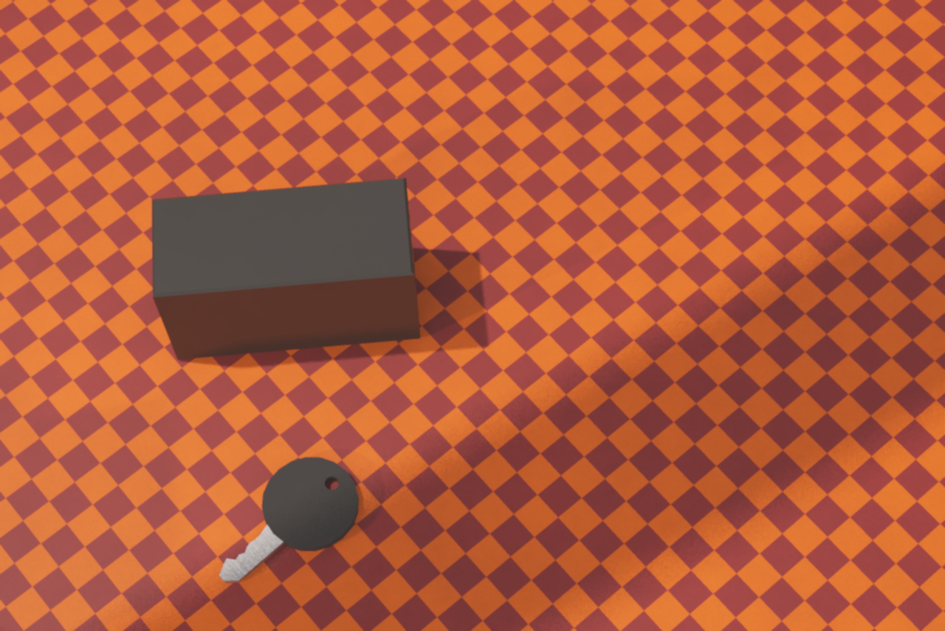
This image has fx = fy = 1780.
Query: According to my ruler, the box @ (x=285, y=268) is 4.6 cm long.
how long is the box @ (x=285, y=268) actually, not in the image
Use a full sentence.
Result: The overall length of the box @ (x=285, y=268) works out to 4.6 cm.
